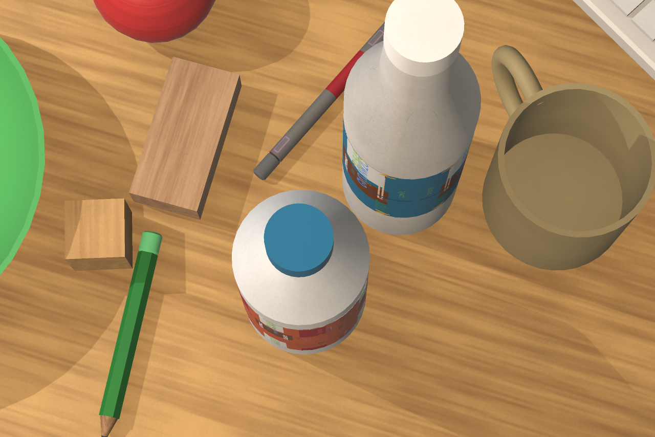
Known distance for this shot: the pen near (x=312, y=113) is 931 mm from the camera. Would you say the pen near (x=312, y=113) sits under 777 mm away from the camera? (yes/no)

no

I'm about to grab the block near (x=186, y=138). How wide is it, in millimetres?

45

